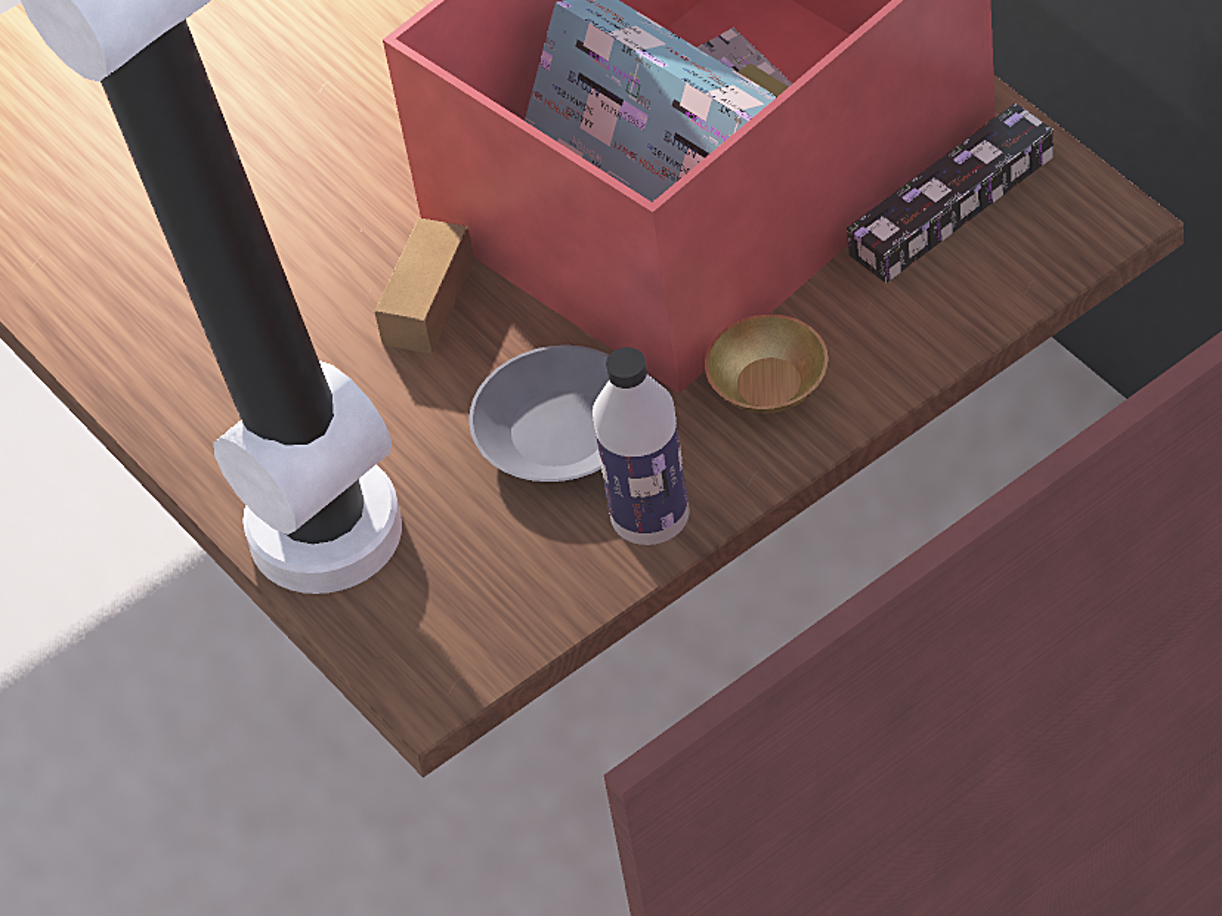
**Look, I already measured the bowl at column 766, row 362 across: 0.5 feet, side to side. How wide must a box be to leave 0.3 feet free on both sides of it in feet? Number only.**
1.1

